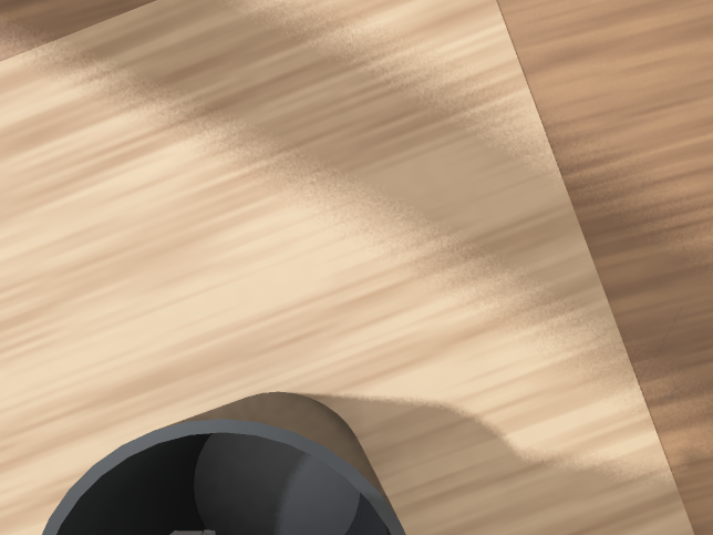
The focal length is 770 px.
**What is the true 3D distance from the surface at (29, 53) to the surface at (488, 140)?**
16.1 cm

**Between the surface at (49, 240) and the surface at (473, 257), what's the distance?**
14.7 cm

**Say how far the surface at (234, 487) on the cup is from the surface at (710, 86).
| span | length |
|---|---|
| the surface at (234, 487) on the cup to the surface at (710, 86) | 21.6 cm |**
21.6 cm

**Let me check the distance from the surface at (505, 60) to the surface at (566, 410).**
12.3 cm

